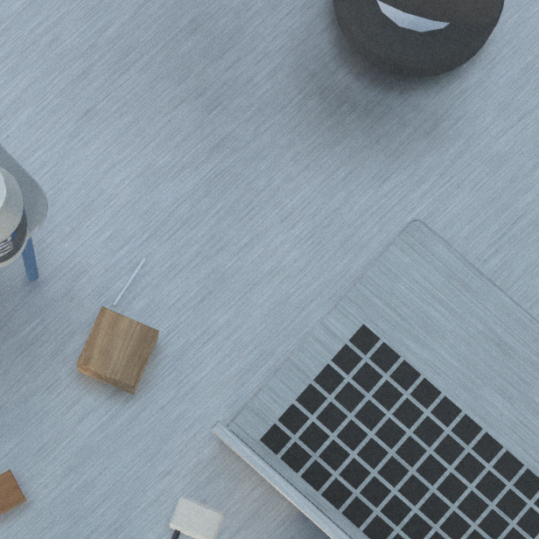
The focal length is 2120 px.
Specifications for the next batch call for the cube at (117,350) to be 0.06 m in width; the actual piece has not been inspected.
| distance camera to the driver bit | 1.51 m |
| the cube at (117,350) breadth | 0.04 m |
